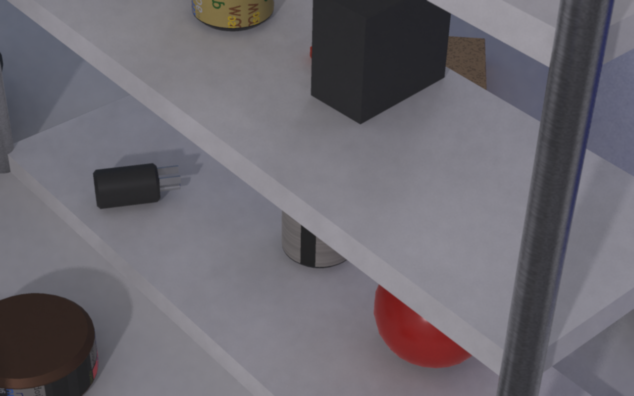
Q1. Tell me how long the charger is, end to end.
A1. 6.2cm.

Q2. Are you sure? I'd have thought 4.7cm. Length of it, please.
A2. 6.2cm.

